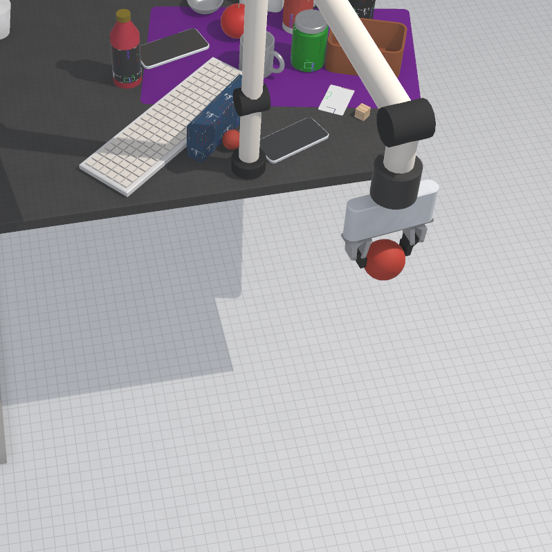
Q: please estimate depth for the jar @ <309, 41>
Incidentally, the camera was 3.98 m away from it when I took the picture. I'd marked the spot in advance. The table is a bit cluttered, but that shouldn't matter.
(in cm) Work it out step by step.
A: Distance from the camera = 398.0 cm (your figure)
Answer: 398.0 cm
